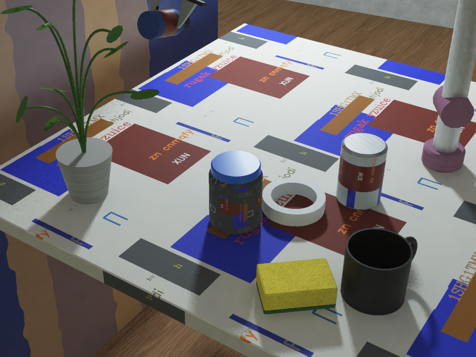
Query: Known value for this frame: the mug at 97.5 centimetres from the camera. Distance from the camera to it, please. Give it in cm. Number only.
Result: 97.5
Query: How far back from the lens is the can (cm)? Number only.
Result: 116.4
